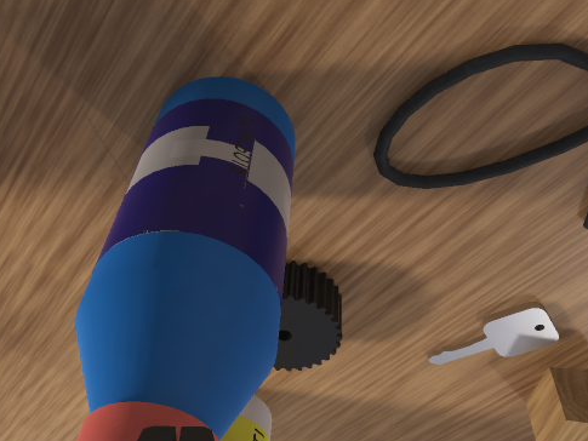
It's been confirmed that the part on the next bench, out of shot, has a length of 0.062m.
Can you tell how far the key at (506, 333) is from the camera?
Its depth is about 0.274m.
